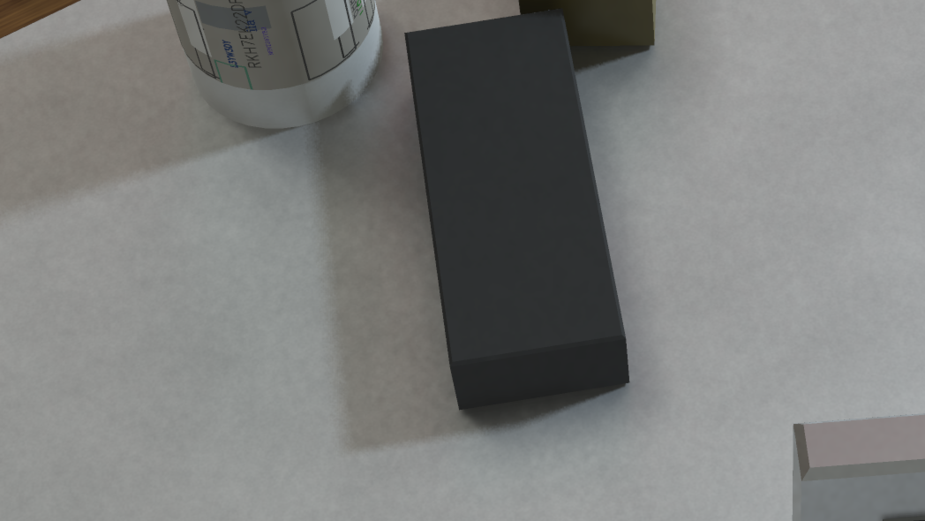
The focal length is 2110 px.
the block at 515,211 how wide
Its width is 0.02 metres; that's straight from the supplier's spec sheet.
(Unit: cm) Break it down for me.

Real size = 2.0 cm (given)
No estimate is needed, so the answer is 2.0 cm.
